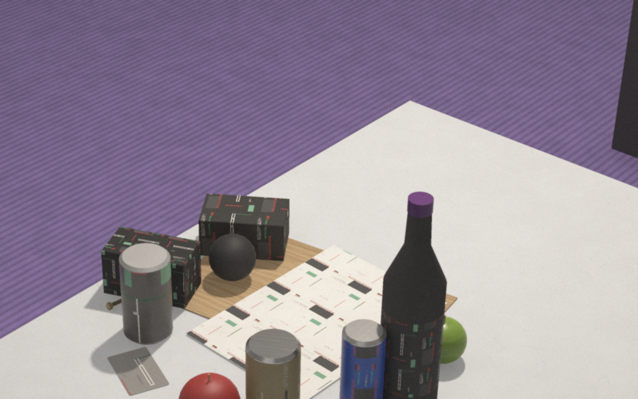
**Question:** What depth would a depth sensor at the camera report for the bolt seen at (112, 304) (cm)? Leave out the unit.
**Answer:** 192

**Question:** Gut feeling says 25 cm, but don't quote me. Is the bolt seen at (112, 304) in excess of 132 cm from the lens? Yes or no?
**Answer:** Yes.

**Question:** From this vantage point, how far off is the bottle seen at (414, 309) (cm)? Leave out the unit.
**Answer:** 165

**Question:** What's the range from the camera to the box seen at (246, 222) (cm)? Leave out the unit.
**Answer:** 200

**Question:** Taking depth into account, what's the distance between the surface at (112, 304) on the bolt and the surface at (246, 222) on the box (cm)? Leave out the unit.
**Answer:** 22

